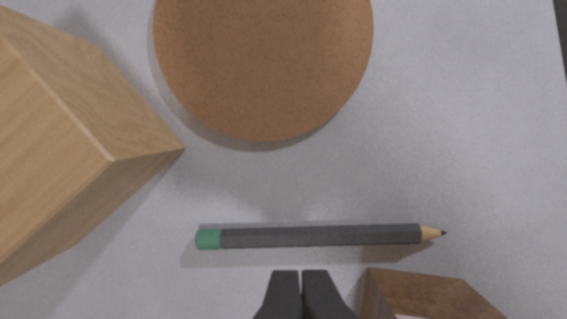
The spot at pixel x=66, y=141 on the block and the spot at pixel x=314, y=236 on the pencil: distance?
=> ~0.106 metres
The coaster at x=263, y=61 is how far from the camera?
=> ~0.16 metres
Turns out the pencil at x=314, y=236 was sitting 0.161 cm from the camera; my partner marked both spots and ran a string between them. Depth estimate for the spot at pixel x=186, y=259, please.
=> ~0.173 metres
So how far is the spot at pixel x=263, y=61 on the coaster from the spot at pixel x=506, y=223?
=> ~0.138 metres
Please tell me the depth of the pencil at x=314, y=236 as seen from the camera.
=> Roughly 0.161 metres. The 0.161 cm figure must have the wrong number or unit.
